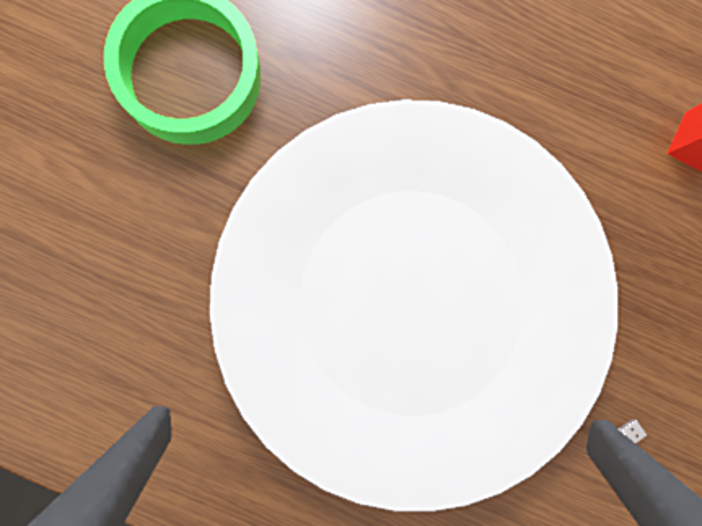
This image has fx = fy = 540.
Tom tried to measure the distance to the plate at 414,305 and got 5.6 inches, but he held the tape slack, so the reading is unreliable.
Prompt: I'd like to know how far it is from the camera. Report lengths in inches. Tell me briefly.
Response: Approximately 13.7 inches.

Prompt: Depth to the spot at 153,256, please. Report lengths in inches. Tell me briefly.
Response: Looks like 13.5 inches.

